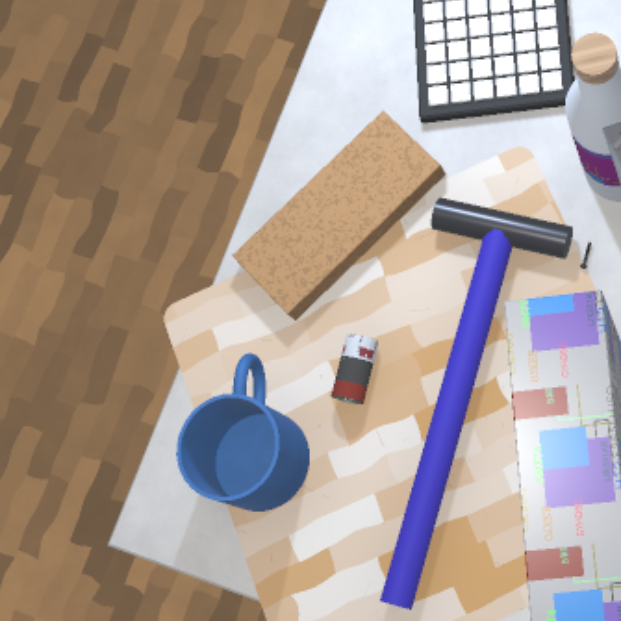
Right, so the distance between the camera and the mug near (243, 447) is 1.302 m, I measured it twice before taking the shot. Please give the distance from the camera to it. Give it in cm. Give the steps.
Depth ≈ 130.2 cm (given)
So the depth is 130.2 cm.
